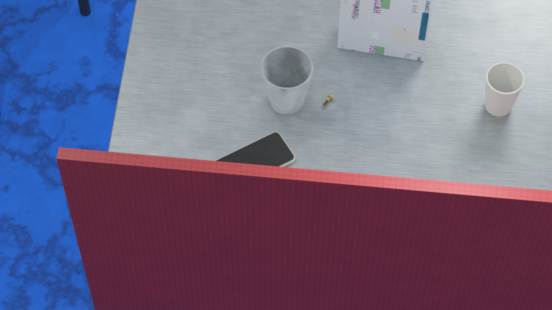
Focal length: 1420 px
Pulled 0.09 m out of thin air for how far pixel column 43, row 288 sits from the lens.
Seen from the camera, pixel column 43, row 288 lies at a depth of 3.31 m.
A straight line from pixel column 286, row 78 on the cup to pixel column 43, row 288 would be 1.07 m long.
